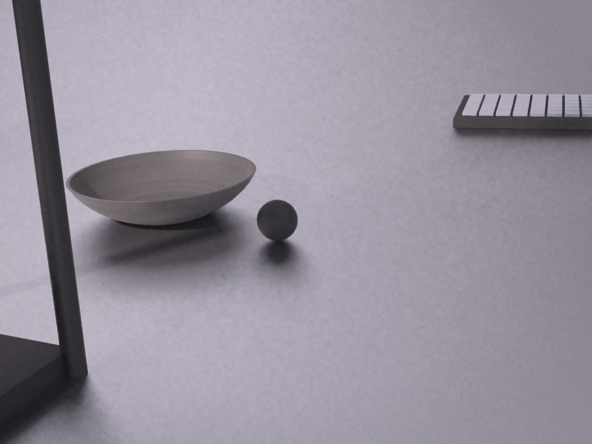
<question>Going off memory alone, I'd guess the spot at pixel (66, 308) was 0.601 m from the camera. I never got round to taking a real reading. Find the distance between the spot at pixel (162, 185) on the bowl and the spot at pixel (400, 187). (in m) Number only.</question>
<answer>0.225</answer>
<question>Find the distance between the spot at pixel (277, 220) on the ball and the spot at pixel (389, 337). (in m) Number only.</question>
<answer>0.189</answer>
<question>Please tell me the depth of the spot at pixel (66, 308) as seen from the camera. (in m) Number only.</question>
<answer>0.547</answer>
